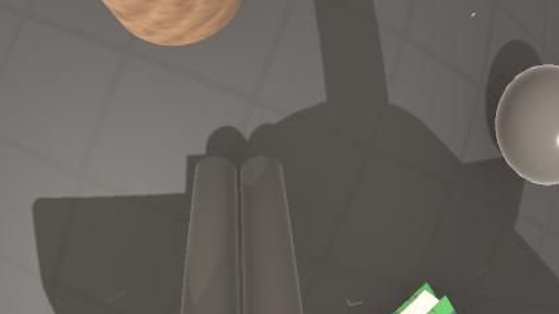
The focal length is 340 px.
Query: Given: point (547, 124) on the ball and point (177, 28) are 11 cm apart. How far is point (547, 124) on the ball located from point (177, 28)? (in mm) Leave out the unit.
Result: 110
